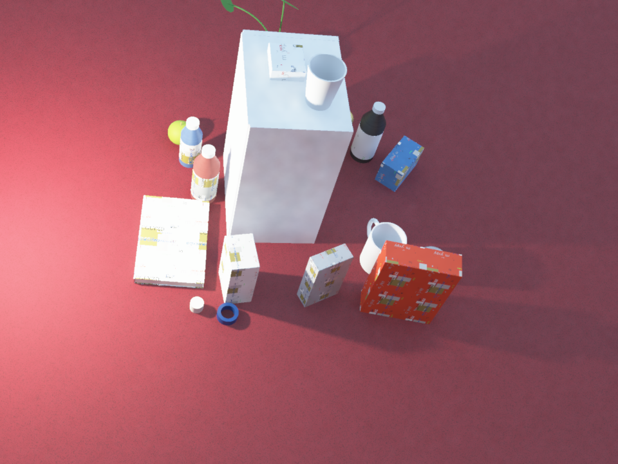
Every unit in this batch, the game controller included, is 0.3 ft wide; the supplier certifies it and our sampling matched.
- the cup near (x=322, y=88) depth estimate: 4.9 ft
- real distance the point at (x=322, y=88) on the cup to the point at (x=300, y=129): 0.3 ft
